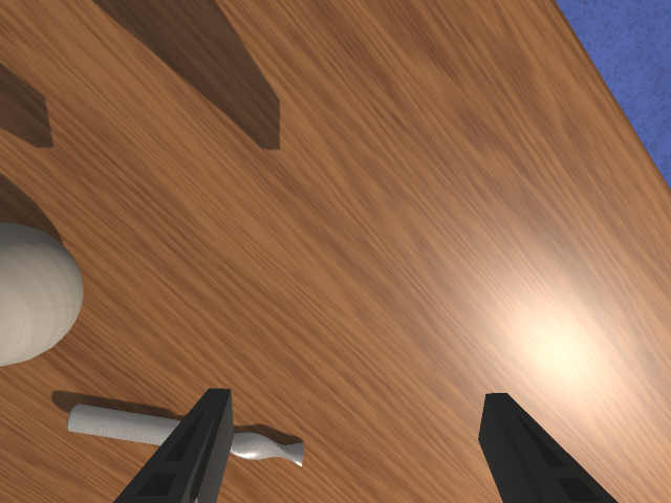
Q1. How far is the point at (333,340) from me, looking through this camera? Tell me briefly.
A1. That's 191mm.

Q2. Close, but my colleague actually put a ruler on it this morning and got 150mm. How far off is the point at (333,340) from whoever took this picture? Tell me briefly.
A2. It's 150mm away.

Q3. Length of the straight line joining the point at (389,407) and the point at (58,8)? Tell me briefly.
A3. Straight line: 147mm.

